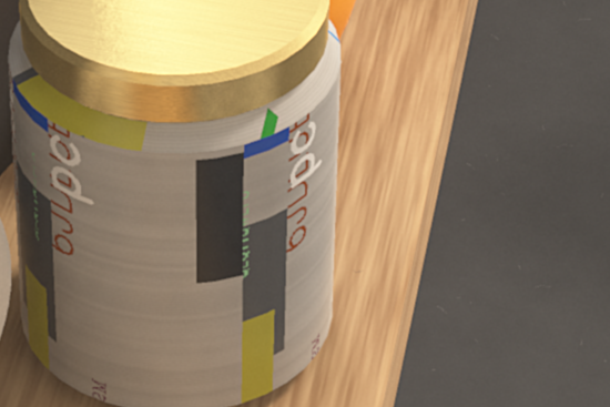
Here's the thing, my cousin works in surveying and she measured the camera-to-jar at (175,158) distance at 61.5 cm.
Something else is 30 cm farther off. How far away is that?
Going by the figure you gave, it's 91.5 cm.
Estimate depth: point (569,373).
Depth: 165.8 cm.
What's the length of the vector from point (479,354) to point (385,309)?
I get 98 cm.
